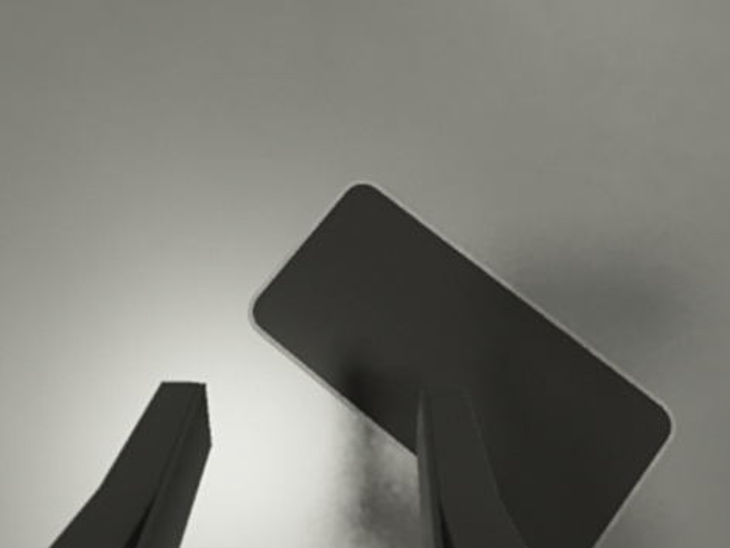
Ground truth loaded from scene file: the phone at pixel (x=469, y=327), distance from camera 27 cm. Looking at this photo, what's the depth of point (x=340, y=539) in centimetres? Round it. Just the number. 27
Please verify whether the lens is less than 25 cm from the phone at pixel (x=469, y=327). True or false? false
